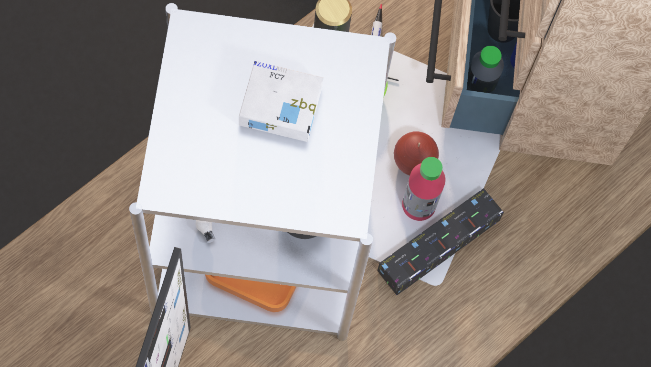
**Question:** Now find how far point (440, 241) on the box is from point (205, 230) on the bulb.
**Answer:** Between point (205, 230) on the bulb and point (440, 241) on the box, the distance is 0.39 meters.

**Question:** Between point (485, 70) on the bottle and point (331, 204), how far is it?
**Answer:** Going straight from point (485, 70) on the bottle to point (331, 204) covers 0.53 meters.

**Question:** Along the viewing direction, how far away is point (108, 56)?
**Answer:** Point (108, 56) is at a depth of 3.24 meters.

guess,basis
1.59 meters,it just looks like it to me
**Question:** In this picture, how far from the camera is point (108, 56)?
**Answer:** The z-distance from the camera to point (108, 56) is 3.24 meters.

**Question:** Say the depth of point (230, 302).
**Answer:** Seen from the camera, point (230, 302) lies at a depth of 2.06 meters.

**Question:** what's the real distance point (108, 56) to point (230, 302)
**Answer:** The distance from point (108, 56) to point (230, 302) is 1.31 meters.

